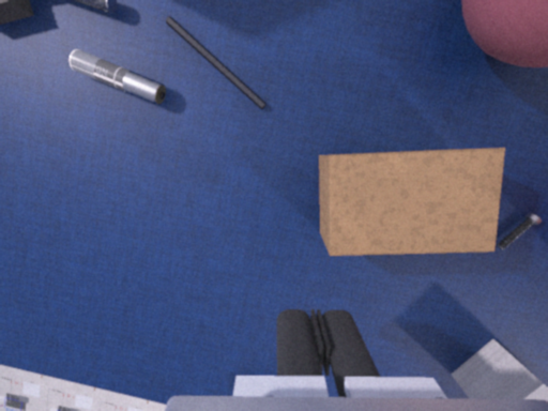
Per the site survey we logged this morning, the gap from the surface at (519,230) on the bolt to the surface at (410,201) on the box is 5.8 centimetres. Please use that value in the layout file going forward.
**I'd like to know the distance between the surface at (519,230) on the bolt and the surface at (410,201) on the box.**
5.8 centimetres

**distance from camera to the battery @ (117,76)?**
approximately 9.6 centimetres

